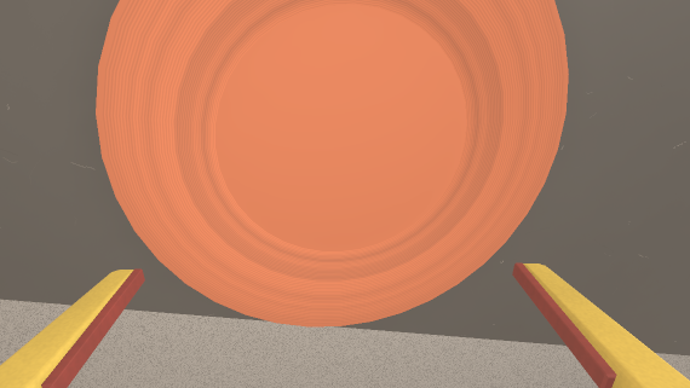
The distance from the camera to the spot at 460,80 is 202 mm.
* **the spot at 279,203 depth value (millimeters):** 213
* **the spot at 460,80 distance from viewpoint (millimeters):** 202
